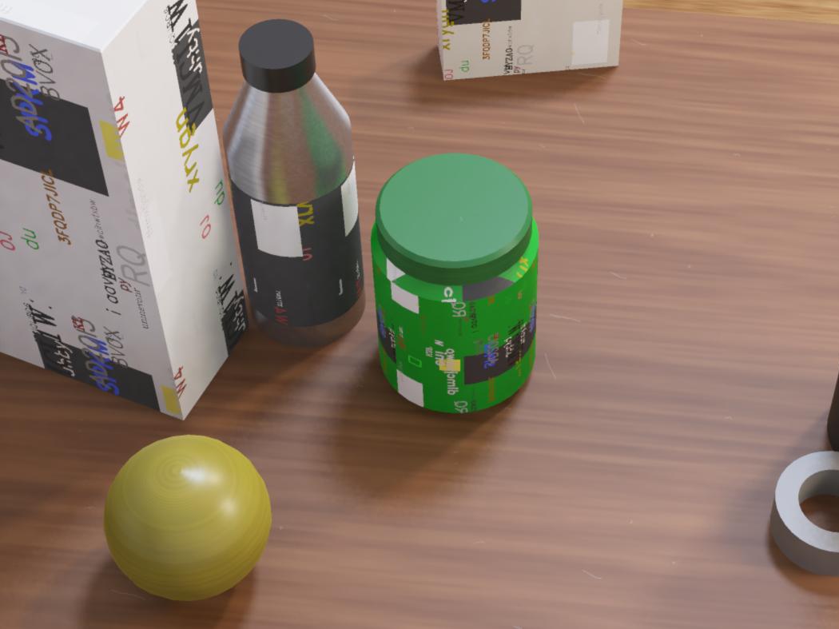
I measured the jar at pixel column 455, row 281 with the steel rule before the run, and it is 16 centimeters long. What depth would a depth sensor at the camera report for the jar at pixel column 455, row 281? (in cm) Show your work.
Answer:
True size ≈ 16.0 cm (your figure)
Opposite edges: (454, 153), (454, 412)
Size in the image = 412 − 153 = 259 px
Focal length ≈ 1800 px
Distance from the camera = focal length × true size / size in the image = 1800 × 16.0 / 259 = 111.2 cm
